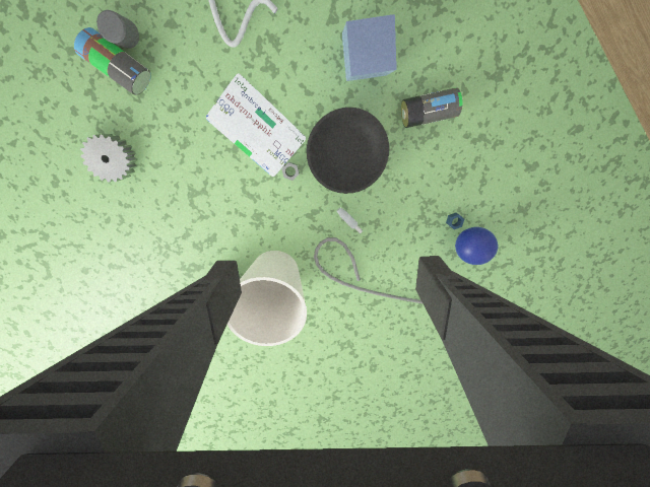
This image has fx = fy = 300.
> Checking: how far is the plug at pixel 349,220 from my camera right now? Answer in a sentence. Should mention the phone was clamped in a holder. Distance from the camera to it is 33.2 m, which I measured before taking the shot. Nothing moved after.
It looks closer to 33.2 cm, so I'd double-check that 33.2 m.
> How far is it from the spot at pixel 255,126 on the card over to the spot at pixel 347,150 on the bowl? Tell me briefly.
Approximately 9.6 cm.
